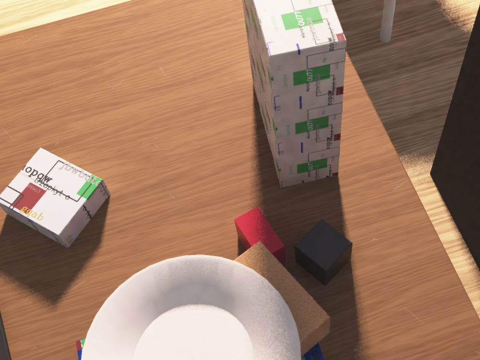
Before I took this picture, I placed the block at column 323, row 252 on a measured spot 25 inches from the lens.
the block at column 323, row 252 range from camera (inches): 25
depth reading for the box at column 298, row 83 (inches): 22
